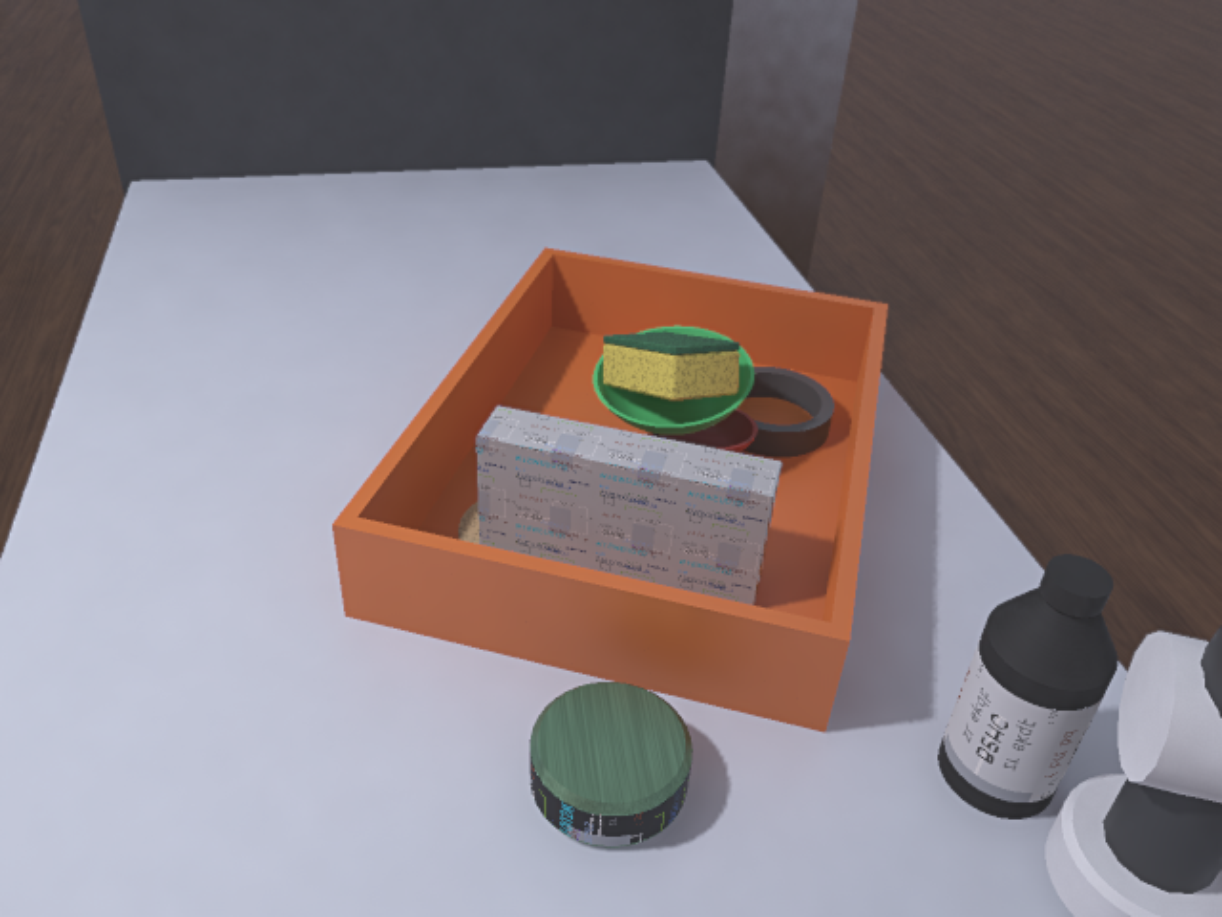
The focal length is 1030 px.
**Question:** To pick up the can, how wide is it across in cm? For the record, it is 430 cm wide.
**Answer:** That 430 cm doesn't fit this picture. I'd estimate 8.2 cm.

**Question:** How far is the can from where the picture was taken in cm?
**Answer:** Roughly 52.6 cm.

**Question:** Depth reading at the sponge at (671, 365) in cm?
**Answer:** Roughly 69.3 cm.

